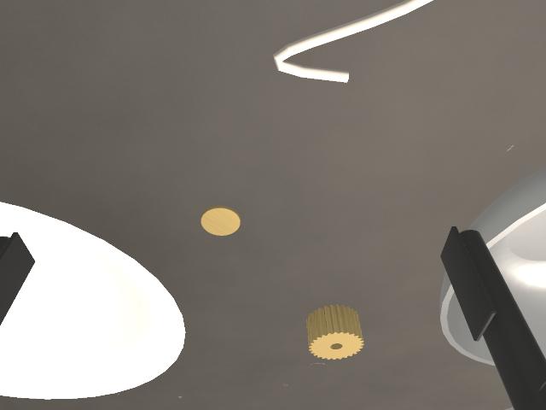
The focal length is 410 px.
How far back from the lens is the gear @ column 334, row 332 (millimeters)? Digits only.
246
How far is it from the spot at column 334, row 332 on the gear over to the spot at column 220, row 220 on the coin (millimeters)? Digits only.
102
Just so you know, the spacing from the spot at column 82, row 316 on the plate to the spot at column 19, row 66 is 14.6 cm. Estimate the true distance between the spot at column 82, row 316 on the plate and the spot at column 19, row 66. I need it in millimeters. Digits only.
146
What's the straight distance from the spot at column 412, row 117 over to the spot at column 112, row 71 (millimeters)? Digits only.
109
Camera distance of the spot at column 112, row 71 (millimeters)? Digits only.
140
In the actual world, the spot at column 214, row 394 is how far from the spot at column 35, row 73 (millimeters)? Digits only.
261
